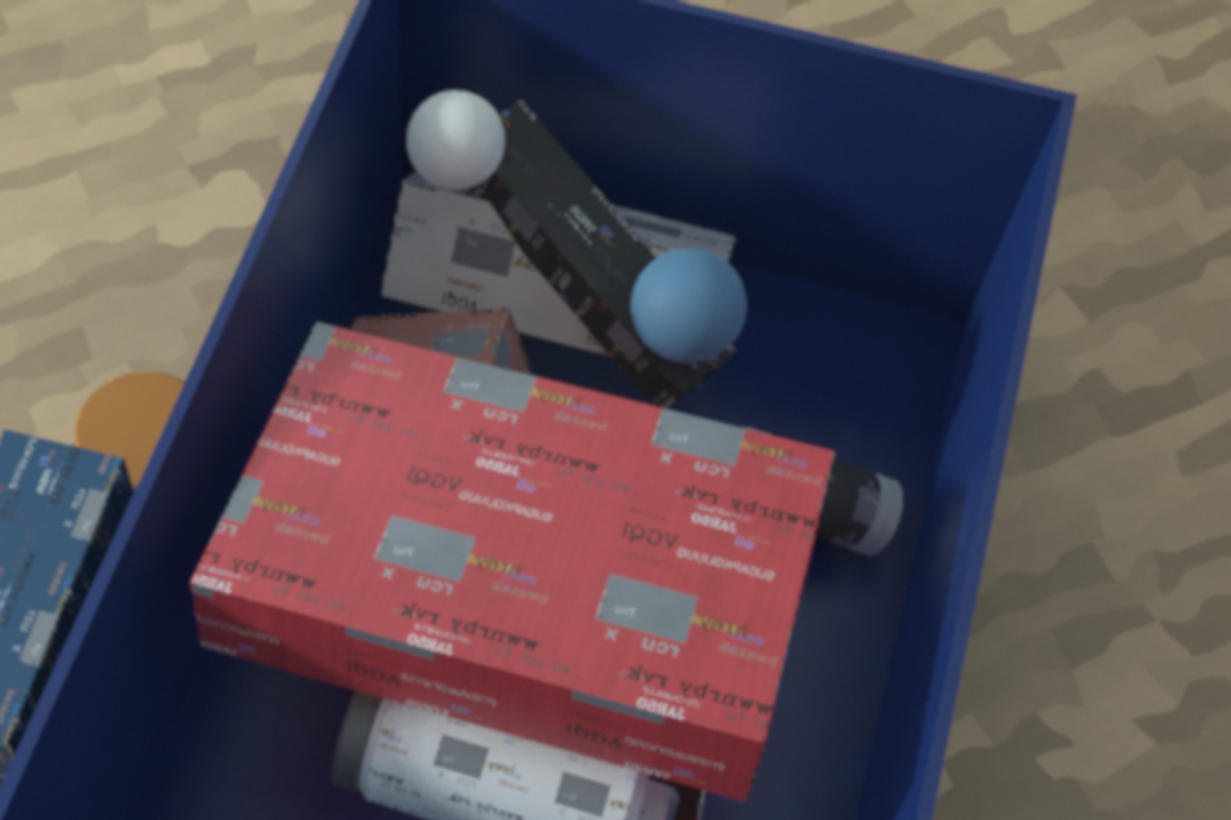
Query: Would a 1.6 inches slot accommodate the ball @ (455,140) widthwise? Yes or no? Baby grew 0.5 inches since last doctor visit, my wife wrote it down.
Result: no
